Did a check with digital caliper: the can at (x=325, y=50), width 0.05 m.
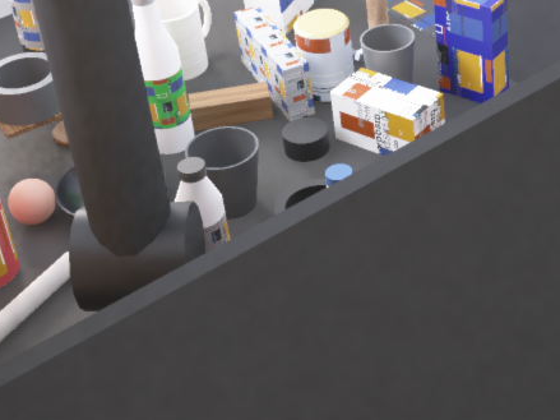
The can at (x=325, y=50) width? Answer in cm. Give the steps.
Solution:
Actual size ≈ 5.0 cm (as stated)
There's nothing to calculate: the width is 5.0 cm.
